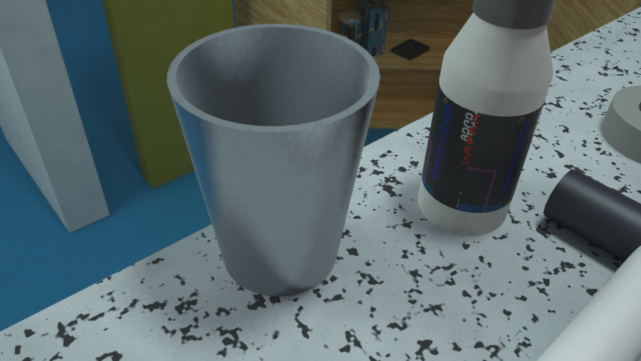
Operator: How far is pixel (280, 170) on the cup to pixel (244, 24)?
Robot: Around 148.4 centimetres
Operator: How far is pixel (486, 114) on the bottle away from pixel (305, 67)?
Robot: Around 7.7 centimetres
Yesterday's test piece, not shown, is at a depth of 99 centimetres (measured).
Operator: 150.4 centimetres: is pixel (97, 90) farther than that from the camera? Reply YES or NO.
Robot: YES
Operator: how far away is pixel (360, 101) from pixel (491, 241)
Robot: Around 12.2 centimetres
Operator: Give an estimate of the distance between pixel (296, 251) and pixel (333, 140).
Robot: Around 5.7 centimetres
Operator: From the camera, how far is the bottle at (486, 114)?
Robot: Around 23.2 centimetres
